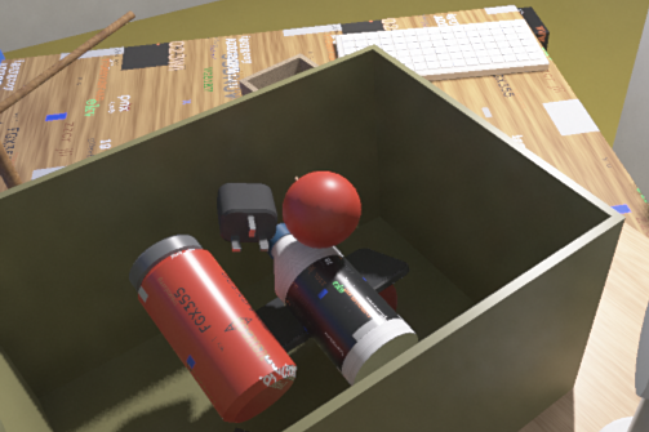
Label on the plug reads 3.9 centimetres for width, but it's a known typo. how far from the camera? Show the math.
Actual size ≈ 4.6 cm
Edges: (218, 217), (276, 217)
Size in pixels = 276 − 218 = 58 px
Focal length ≈ 700 px
Distance from the camera = focal length × actual size ÷ size in pixels = 700 × 4.6 ÷ 58 = 55.5 cm
